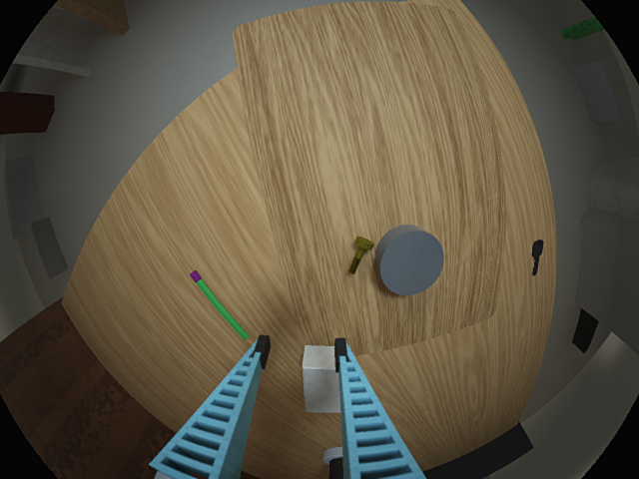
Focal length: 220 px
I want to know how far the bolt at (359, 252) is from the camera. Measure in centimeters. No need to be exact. 16 centimeters
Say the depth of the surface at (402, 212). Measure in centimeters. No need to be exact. 16 centimeters
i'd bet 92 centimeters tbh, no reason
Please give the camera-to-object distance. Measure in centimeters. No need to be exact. 16 centimeters
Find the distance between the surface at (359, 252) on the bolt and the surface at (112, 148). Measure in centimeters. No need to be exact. 136 centimeters
